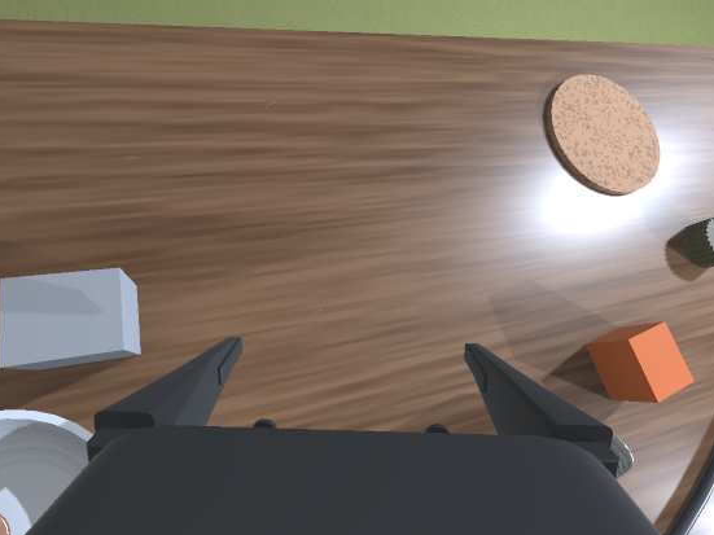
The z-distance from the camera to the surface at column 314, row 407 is 210 millimeters.
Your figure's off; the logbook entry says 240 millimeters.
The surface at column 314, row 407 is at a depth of 240 millimeters.
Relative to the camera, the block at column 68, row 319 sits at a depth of 181 millimeters.
